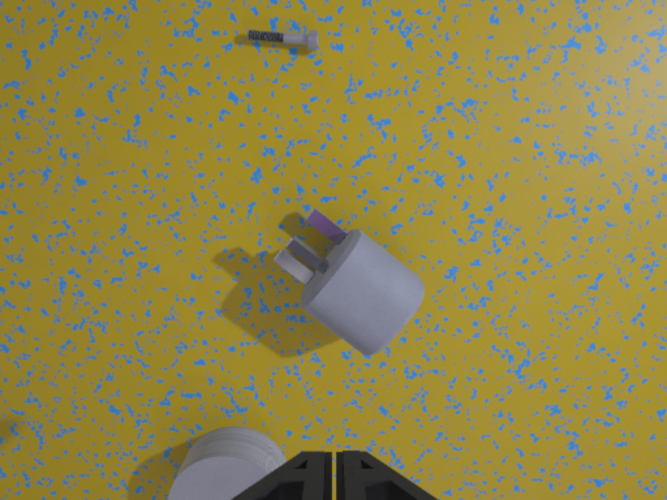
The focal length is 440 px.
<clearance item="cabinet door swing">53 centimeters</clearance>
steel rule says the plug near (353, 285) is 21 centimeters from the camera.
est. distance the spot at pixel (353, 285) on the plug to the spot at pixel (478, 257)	9 centimeters
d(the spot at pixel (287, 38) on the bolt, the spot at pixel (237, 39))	3 centimeters
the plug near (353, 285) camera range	21 centimeters
